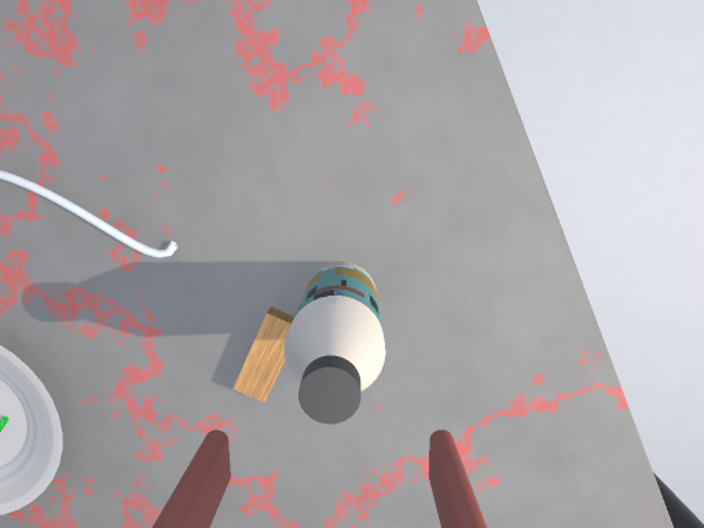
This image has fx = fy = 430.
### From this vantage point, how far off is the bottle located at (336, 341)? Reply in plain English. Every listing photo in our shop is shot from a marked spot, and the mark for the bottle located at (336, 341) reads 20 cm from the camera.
The answer is 20 cm.

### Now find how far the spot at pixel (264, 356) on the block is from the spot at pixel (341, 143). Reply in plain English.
It comes to 16.3 cm.

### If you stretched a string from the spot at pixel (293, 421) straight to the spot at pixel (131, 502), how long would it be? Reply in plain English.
It comes to 16 cm.

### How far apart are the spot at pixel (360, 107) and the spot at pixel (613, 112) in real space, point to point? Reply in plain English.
Straight line: 92.7 cm.

